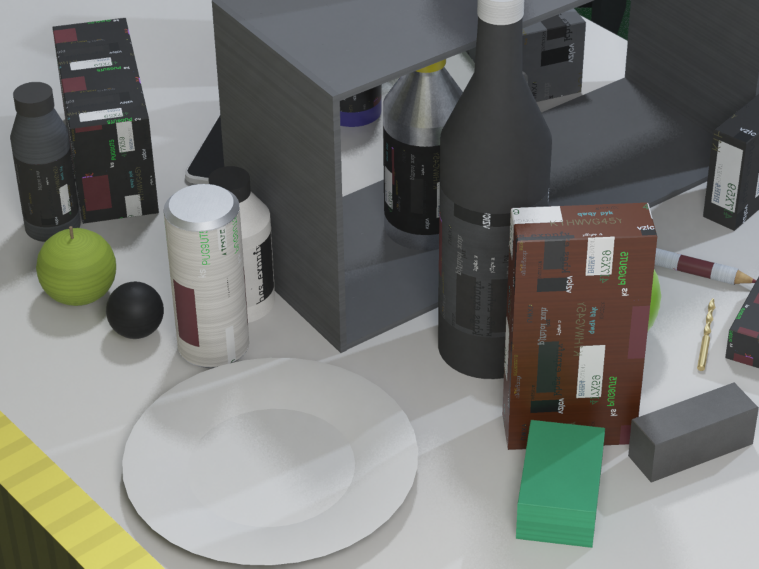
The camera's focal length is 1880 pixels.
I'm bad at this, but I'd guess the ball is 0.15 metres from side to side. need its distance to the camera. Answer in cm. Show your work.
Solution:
Real size ≈ 4.2 cm
Edge pixels: (105, 310), (163, 310)
Apparent size = 163 - 105 = 58 px
Distance from the camera = focal length × real size / apparent size = 1880 × 4.2 / 58 = 136.1 cm
